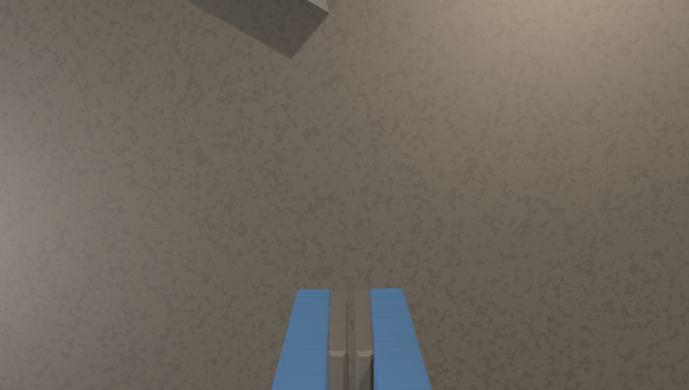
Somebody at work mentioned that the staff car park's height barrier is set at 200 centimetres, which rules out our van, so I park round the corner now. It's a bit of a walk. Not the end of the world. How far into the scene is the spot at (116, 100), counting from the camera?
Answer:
21.4 centimetres
